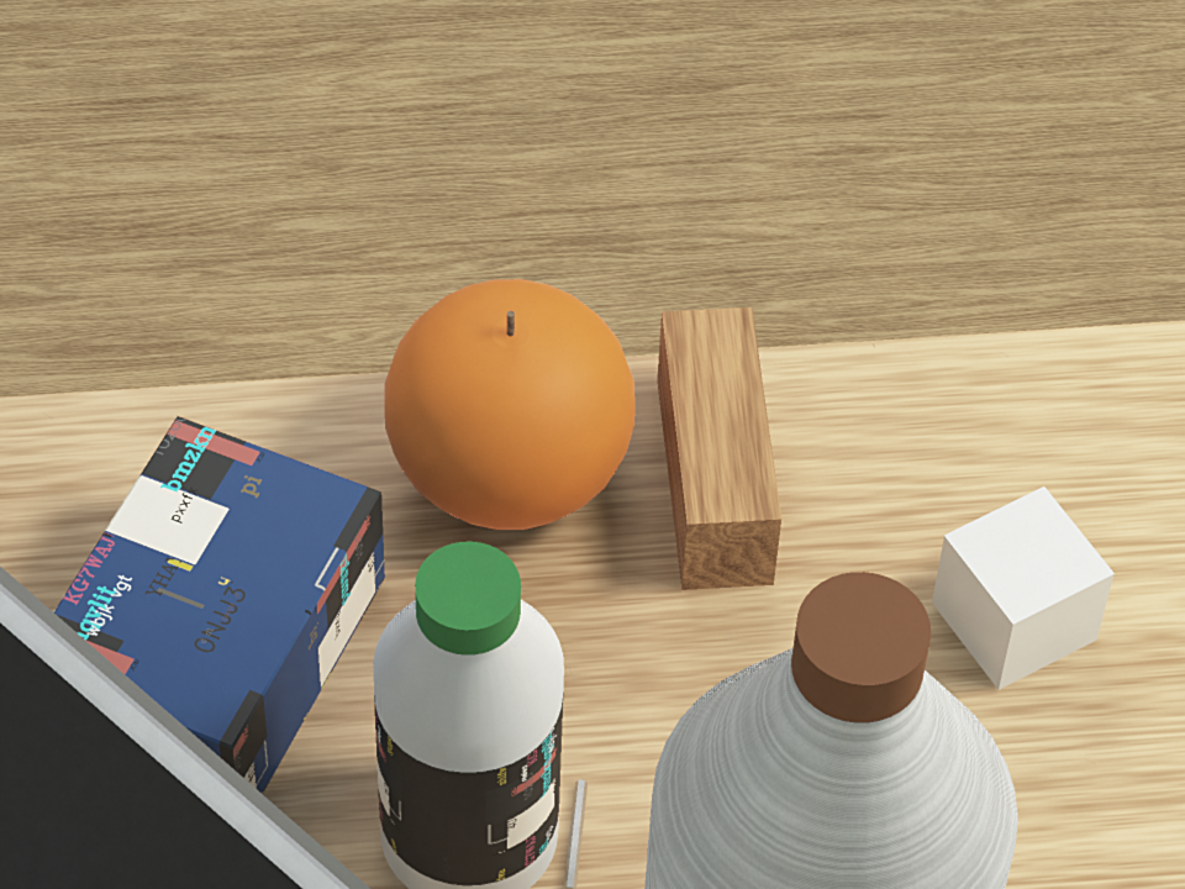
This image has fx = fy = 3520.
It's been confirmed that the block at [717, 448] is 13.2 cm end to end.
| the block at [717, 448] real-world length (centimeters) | 13.2 |
